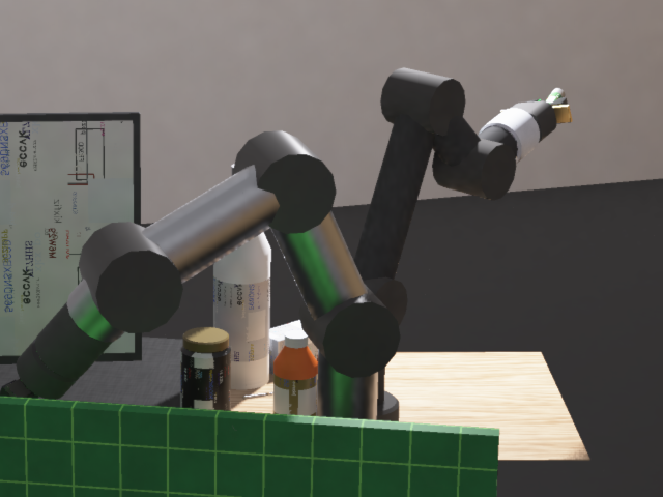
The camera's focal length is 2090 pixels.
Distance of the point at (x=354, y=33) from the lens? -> about 5.72m
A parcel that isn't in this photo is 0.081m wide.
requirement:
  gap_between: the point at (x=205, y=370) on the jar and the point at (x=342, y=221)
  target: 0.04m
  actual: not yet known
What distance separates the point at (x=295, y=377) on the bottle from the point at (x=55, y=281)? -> about 0.33m
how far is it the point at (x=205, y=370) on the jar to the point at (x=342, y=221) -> about 3.1m
